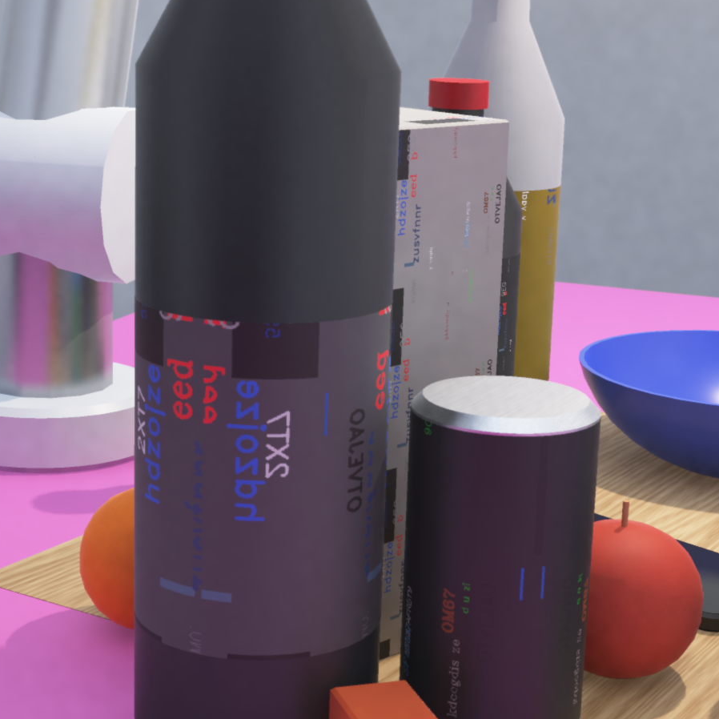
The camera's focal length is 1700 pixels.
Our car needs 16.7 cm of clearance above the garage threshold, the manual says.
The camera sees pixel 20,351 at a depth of 89.6 cm.
